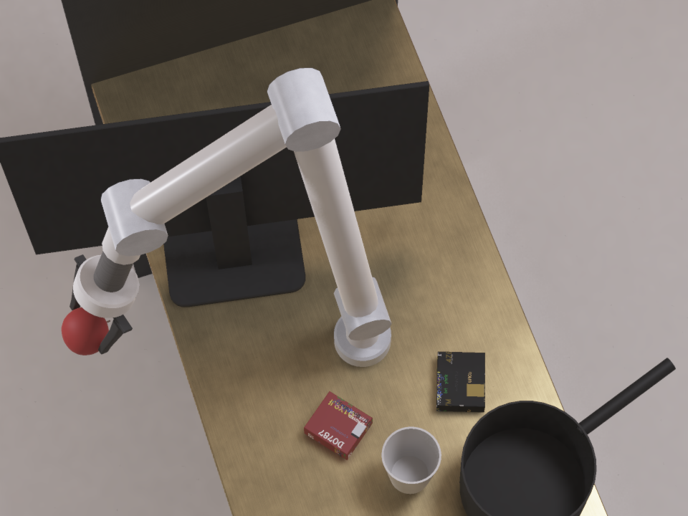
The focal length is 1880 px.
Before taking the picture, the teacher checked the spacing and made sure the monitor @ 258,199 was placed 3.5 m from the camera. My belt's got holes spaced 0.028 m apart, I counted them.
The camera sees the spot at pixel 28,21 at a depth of 5.09 m.
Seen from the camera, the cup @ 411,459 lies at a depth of 3.53 m.
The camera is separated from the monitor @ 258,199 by 3.5 m.
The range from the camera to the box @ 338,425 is 3.53 m.
